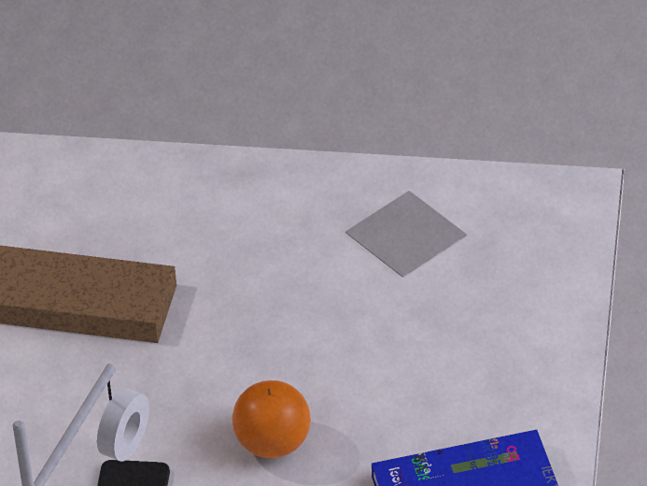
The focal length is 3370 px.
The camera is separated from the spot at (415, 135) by 5.28 meters.
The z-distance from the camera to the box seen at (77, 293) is 3.73 meters.
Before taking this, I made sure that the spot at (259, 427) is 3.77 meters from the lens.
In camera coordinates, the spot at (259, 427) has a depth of 3.77 meters.
